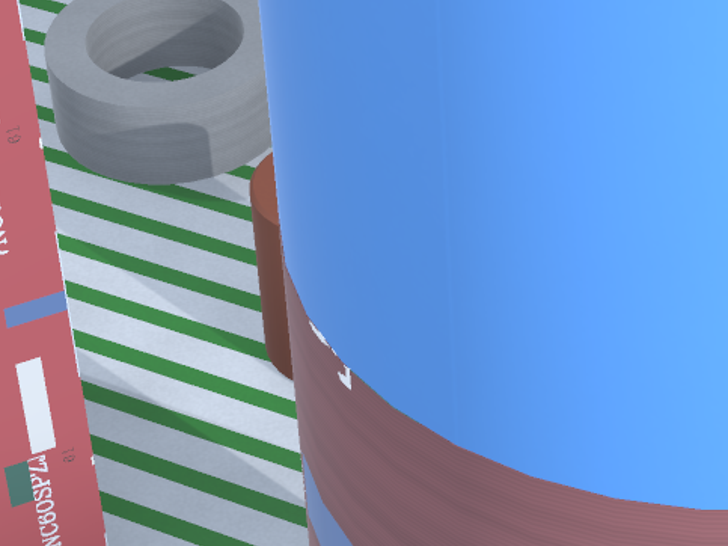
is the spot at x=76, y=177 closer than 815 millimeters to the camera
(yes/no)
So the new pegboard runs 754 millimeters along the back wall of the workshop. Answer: yes
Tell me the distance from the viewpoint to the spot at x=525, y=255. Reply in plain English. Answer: The depth of the spot at x=525, y=255 is 210 millimeters.
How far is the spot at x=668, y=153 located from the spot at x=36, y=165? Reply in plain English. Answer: The straight-line distance between the spot at x=668, y=153 and the spot at x=36, y=165 is 191 millimeters.
